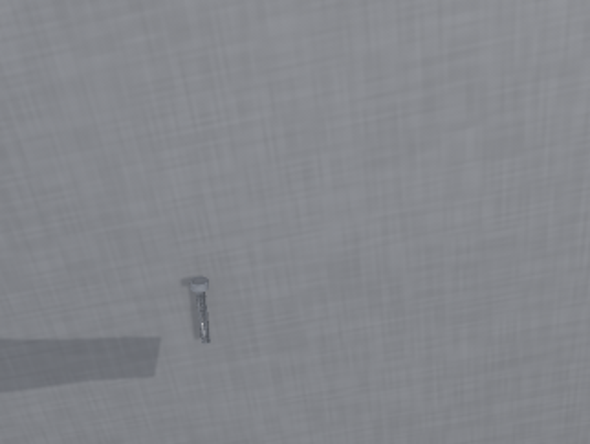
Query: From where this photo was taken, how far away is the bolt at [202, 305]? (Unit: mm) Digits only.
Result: 224
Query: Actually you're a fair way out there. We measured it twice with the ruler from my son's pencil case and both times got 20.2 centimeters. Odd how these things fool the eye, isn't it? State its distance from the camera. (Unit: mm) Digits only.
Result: 202
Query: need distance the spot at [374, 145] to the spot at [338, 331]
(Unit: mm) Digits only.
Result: 57
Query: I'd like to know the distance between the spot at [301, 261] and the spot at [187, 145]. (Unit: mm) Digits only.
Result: 46
